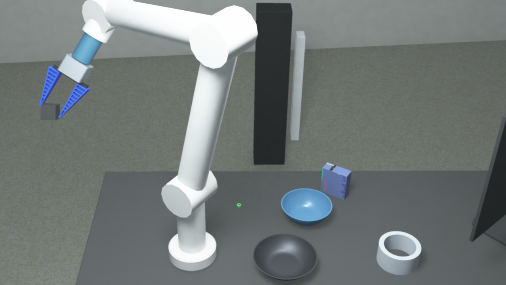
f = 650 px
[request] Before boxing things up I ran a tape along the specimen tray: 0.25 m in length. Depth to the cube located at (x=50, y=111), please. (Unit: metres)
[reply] 1.61
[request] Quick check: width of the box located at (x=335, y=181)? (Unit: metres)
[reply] 0.08
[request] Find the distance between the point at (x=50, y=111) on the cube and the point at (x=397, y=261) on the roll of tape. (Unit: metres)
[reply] 0.91
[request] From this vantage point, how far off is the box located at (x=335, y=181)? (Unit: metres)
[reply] 1.73
